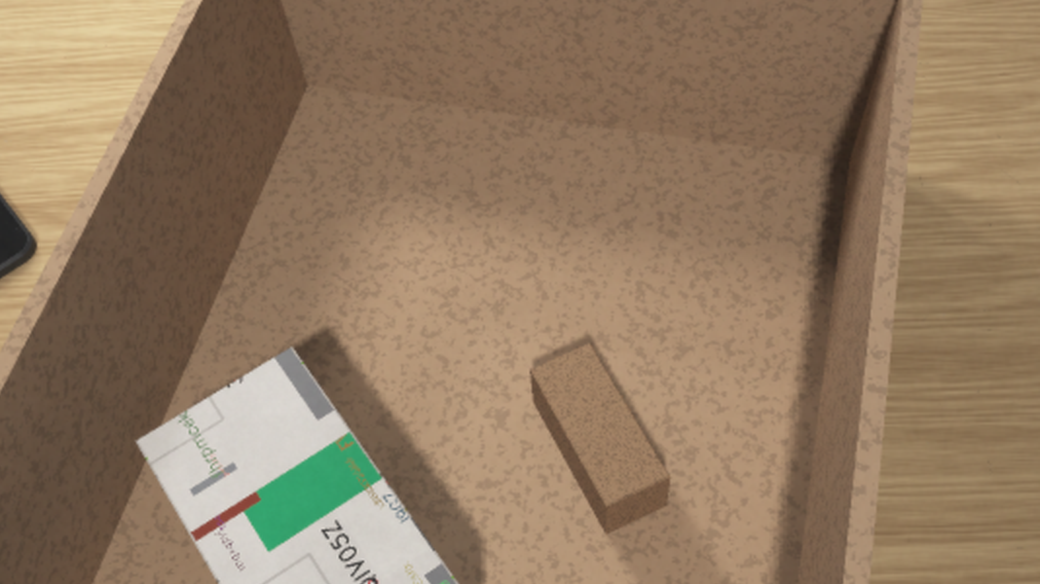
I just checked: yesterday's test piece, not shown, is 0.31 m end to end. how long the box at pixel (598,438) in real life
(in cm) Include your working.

Depth ≈ 47.3 cm
Opposite edges: (557, 359), (642, 514)
Span in the image = √((642 - 557)² + (514 - 359)²) = 177 px
Focal length ≈ 1140 px
Physical span = depth · span in the image / focal length = 47.3 · 177 / 1140 = 7.3 cm
